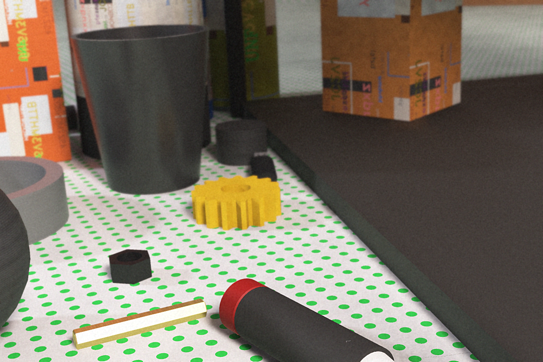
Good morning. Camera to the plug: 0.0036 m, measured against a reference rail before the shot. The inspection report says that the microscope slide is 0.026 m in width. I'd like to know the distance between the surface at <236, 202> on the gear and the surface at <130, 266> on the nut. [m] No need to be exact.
0.07 m.
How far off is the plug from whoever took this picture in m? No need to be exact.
It looks closer to 0.43 m, so I'd double-check that 0.0036 m.
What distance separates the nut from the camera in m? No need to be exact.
0.31 m.
